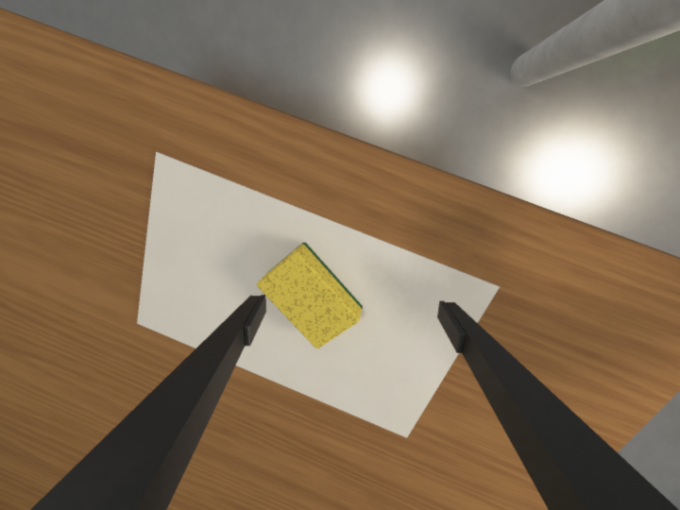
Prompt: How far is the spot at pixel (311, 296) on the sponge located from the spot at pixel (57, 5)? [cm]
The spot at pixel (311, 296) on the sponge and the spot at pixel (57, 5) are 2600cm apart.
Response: About 161.4cm, going by the photo. Is 2600cm a typo?

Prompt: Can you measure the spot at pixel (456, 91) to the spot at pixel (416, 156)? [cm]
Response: 22.8cm

